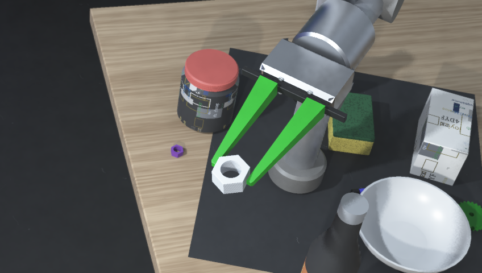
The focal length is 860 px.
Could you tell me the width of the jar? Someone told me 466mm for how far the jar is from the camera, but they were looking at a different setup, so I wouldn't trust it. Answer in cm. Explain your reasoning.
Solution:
Depth ≈ 122.2 cm
Opposite edges: (180, 86), (236, 94)
Size in pixels = sqrt((236 - 180)^2 + (94 - 86)^2) = 57 px
Actual size = depth * size in pixels / focal length = 122.2 * 57 / 860 = 8.1 cm
